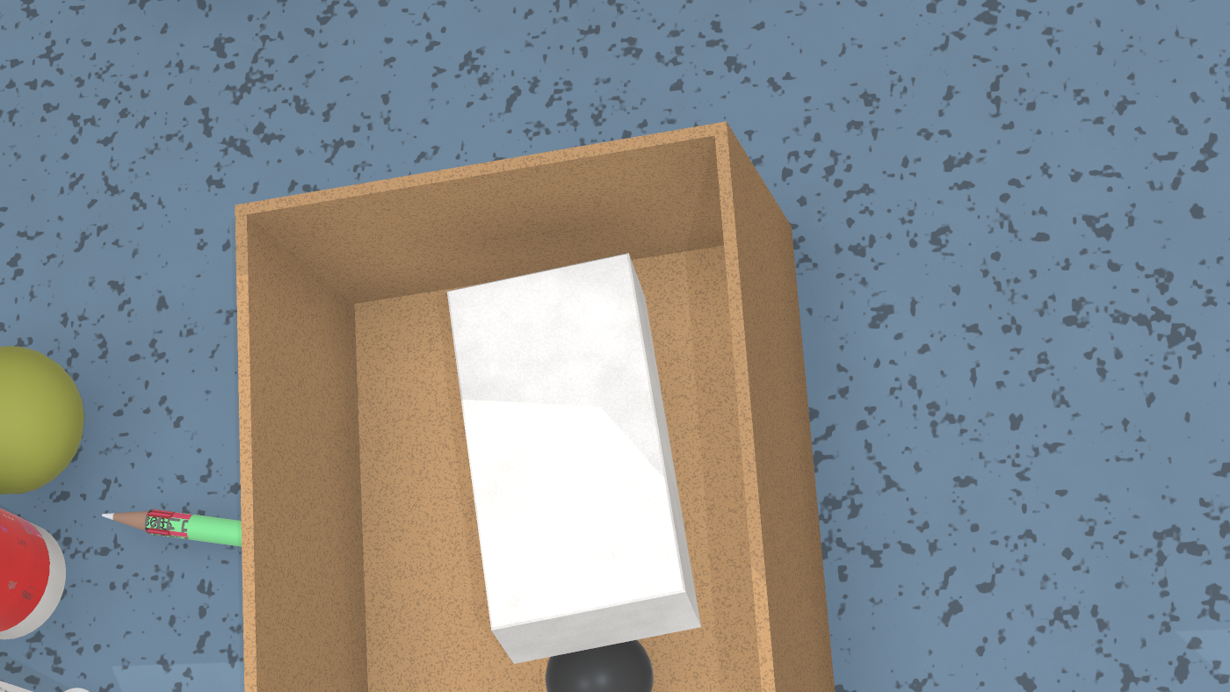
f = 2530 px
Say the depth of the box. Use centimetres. 97.5 centimetres
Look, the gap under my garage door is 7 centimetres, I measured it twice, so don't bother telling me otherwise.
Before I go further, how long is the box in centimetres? 15.1 centimetres
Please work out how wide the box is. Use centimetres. 7.8 centimetres
